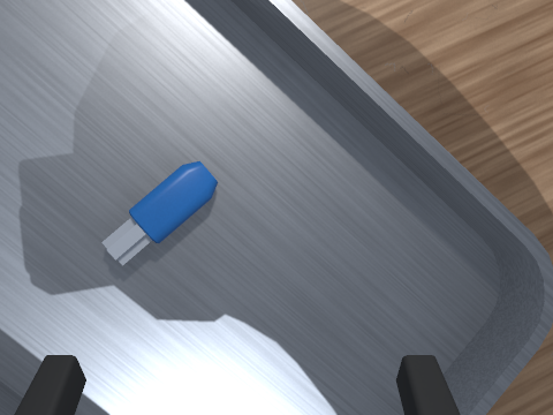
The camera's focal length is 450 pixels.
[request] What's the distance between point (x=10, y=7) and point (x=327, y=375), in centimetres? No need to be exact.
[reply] 19
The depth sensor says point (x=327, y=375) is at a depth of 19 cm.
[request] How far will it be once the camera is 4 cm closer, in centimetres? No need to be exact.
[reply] 15
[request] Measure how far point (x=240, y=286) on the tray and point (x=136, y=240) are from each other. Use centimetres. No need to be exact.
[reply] 5
